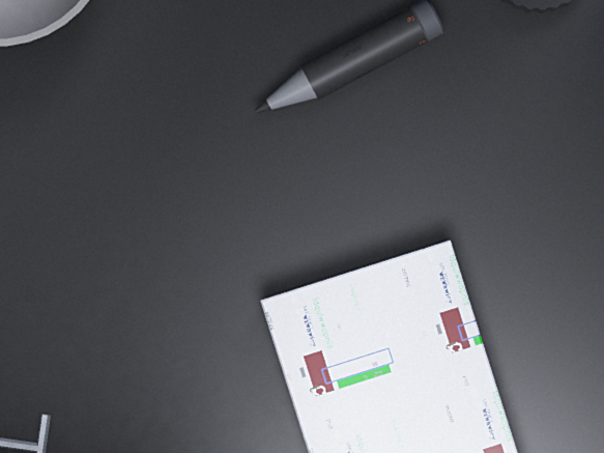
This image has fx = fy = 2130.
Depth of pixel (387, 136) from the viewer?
922 mm
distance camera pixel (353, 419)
898 mm
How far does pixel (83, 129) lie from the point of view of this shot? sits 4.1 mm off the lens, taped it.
That 4.1 mm doesn't fit this picture. I'd estimate 928 mm.
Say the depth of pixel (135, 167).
926 mm
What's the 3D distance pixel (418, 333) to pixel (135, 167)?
143 mm
